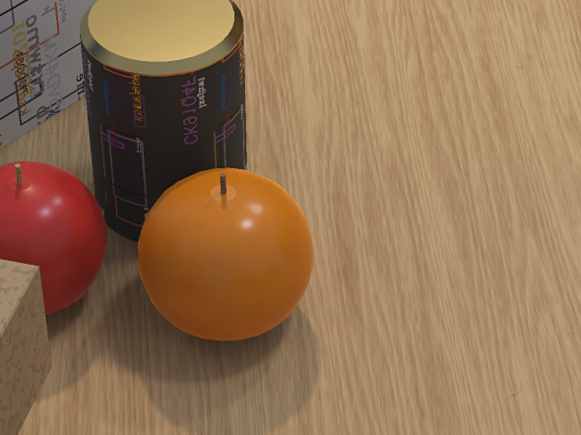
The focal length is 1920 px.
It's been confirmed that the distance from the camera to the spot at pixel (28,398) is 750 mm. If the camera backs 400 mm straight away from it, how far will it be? It works out to 1150 mm.
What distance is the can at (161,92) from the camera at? 849 mm from the camera.
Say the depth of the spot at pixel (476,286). That's 895 mm.
